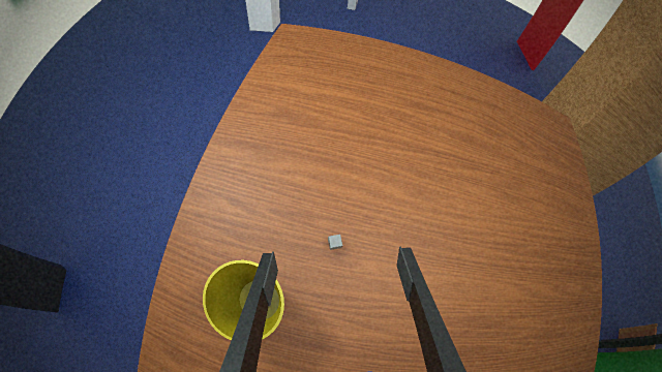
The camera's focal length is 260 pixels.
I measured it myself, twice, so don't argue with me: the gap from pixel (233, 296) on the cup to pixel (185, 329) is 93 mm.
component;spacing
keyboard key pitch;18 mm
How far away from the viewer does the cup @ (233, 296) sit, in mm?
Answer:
263 mm
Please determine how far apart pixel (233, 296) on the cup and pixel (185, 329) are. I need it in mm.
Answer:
93 mm
